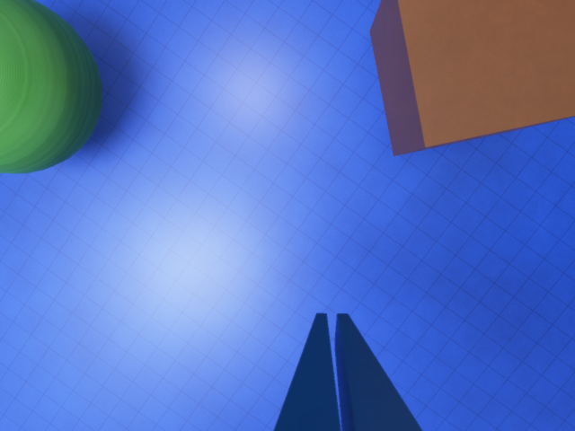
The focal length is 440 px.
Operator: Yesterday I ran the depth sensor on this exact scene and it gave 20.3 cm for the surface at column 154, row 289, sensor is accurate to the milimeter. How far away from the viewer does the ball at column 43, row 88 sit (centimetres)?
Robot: The camera is 14.5 cm from the ball at column 43, row 88.
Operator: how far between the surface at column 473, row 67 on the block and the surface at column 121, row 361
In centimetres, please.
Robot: 19.2 cm
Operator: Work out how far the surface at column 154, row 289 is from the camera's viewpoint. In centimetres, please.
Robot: Using the given value, 20.3 cm.
